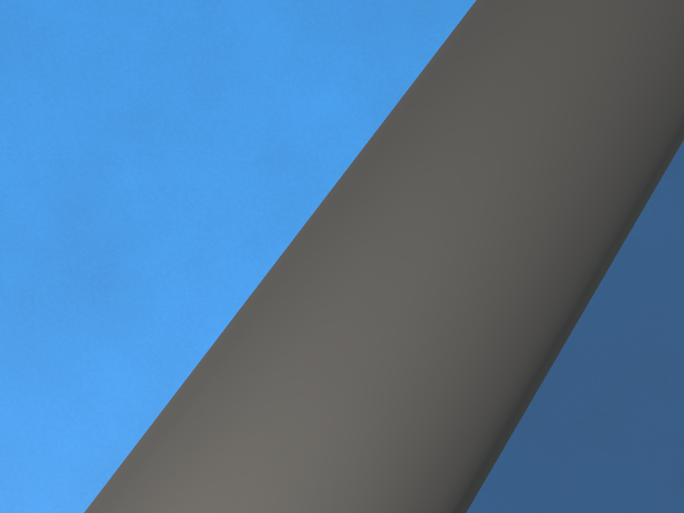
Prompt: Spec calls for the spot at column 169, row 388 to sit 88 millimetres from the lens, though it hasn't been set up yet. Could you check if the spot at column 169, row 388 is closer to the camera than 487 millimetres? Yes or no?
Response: no

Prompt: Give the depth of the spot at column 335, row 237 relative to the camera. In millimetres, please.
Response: 472

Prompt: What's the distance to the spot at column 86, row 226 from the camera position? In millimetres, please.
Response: 767

